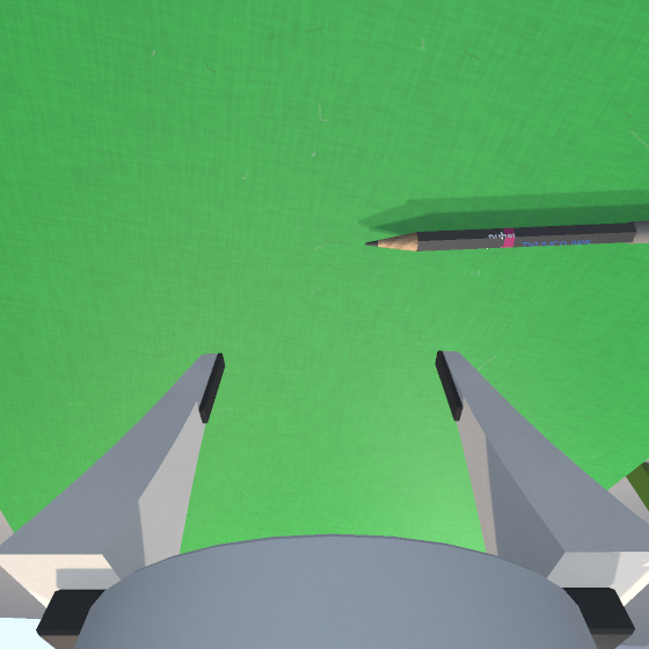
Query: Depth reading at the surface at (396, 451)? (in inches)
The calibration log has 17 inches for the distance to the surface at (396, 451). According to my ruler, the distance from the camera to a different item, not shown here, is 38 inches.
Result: 17 inches
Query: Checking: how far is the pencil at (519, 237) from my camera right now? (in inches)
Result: 10 inches
